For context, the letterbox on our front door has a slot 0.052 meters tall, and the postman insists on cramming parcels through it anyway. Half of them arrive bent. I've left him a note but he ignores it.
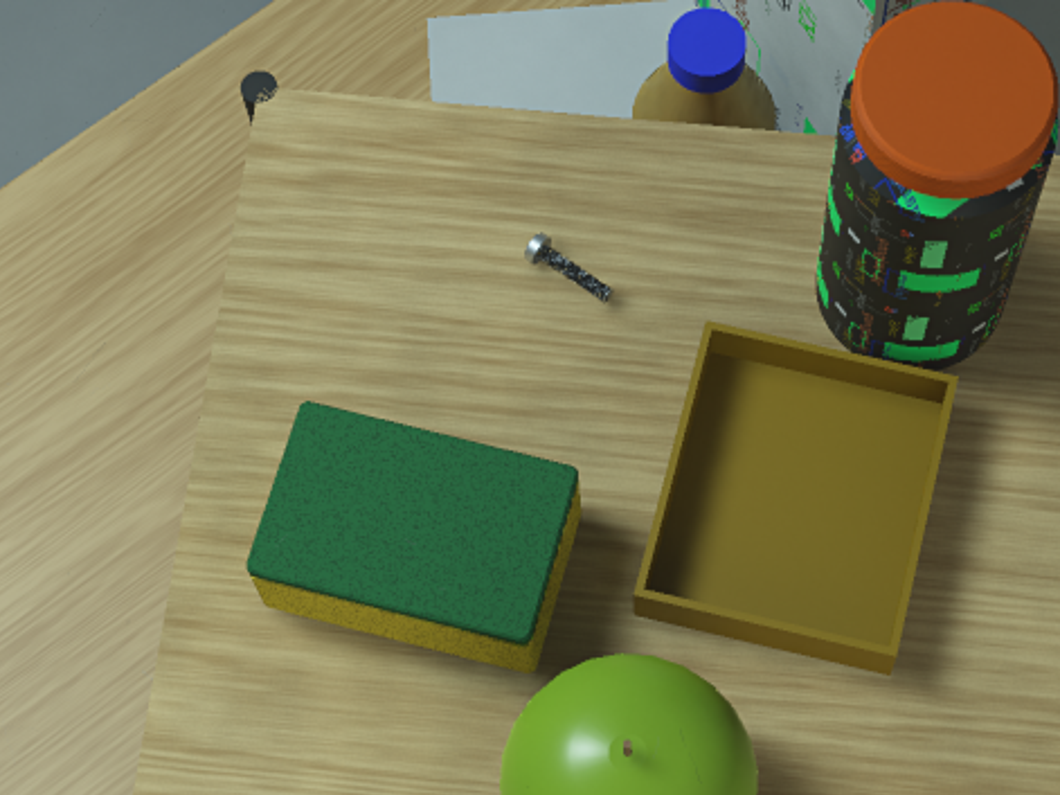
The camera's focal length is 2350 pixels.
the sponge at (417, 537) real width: 0.069 meters
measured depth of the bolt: 0.831 meters
